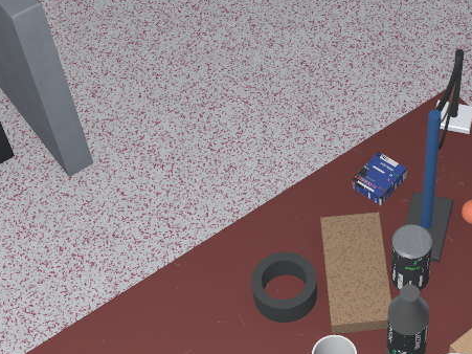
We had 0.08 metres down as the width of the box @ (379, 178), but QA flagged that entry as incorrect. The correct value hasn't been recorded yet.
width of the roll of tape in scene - 0.11 metres
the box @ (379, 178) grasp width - 0.09 metres
